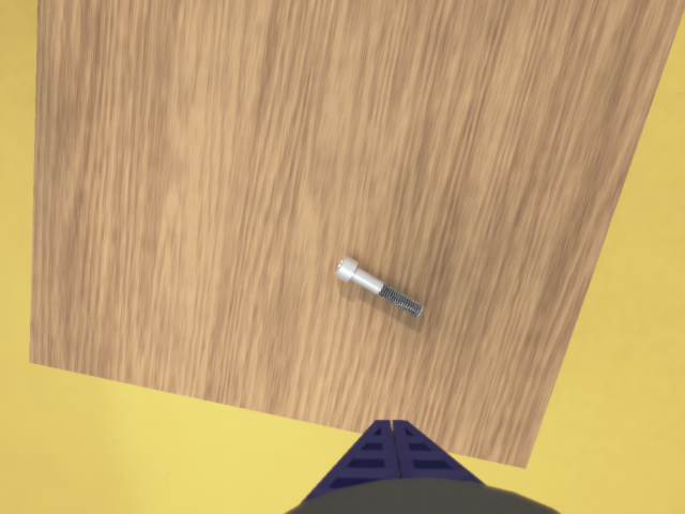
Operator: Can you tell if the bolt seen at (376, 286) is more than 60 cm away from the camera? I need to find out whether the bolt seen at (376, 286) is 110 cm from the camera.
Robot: No
